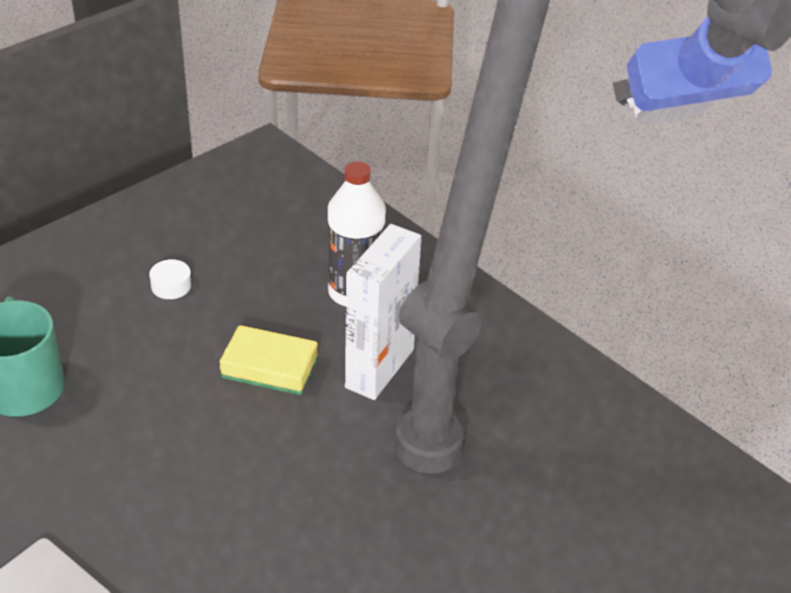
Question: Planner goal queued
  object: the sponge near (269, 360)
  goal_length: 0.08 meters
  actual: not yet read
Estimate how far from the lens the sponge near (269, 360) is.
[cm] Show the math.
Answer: Physical size ≈ 10.1 cm
Endpoints: (227, 350), (312, 369)
Size in pixels = √((312 − 227)² + (369 − 350)²) = 87 px
Focal length ≈ 1200 px
Depth = focal length × physical size ÷ size in pixels = 1200 × 10.1 ÷ 87 = 139.3 cm
